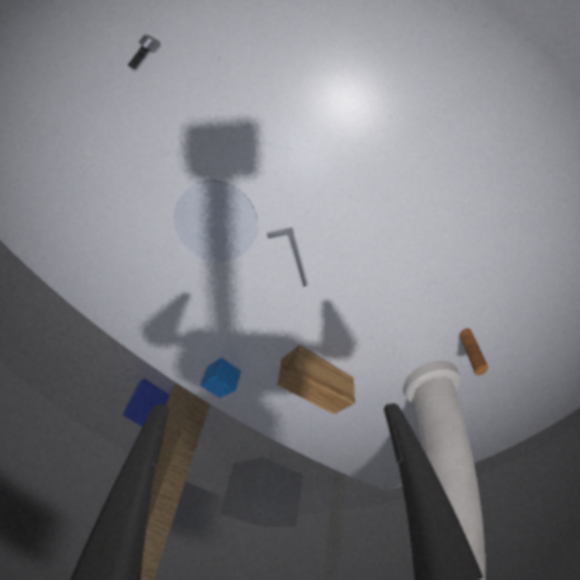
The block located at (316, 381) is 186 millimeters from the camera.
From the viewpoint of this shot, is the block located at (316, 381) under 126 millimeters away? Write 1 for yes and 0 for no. 0
